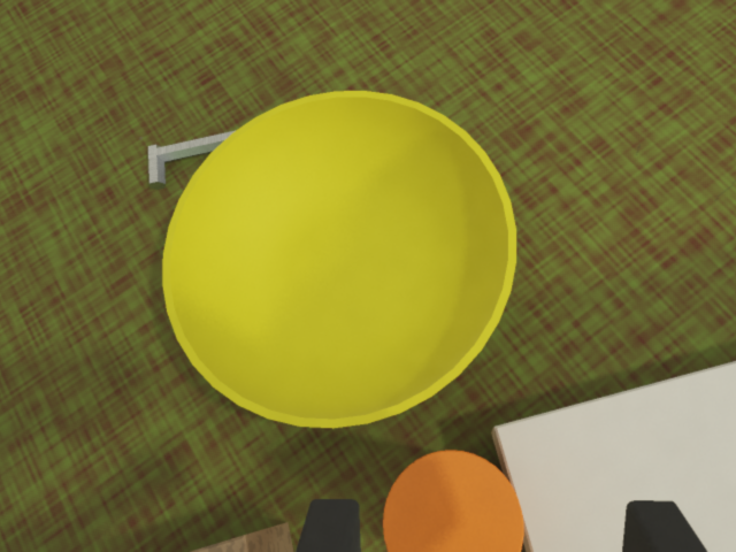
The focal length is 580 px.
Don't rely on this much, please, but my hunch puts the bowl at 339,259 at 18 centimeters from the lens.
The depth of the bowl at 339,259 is 26 centimeters.
